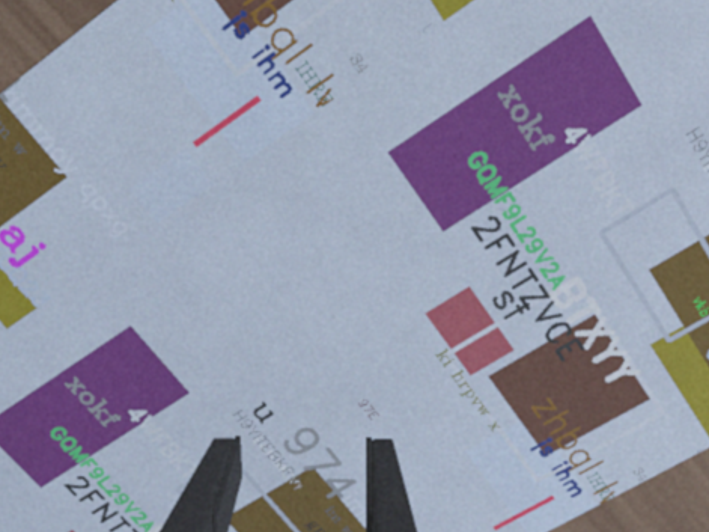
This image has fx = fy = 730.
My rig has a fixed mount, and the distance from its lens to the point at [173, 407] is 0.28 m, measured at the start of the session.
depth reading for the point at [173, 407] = 0.28 m
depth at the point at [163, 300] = 0.26 m
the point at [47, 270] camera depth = 0.26 m
